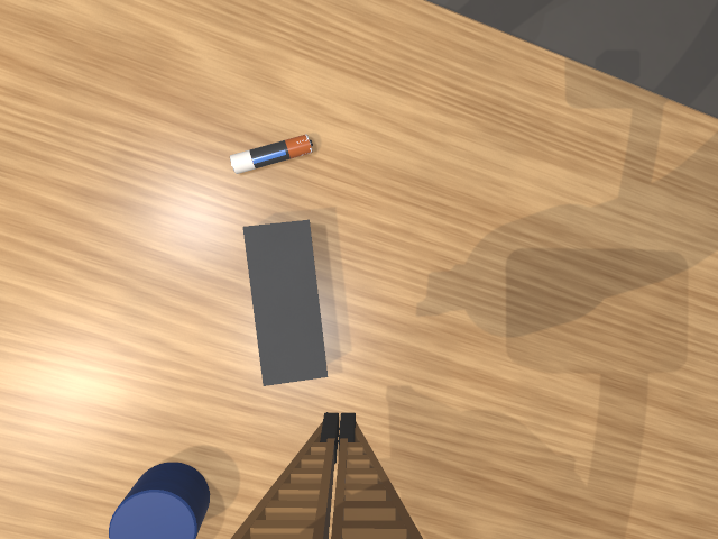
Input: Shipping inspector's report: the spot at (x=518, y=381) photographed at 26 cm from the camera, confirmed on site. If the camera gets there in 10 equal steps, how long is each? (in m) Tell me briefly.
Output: That comes to 0.026 meters.
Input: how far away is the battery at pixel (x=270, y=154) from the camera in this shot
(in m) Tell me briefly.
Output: The depth is 0.227 meters.
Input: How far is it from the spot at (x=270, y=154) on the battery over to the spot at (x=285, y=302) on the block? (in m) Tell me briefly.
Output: 0.079 meters
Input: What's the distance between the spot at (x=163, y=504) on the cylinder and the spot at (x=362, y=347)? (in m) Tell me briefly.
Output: 0.128 meters
